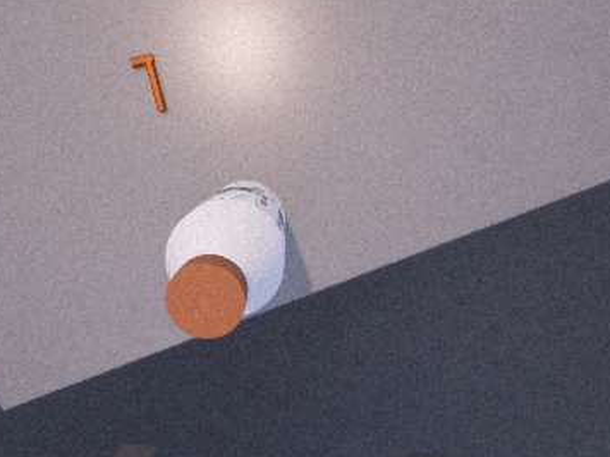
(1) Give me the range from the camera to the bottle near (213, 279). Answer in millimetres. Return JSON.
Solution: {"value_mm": 151}
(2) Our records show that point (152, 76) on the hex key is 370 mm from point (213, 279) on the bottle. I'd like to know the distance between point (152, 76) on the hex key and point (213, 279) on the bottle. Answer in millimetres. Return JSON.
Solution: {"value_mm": 370}
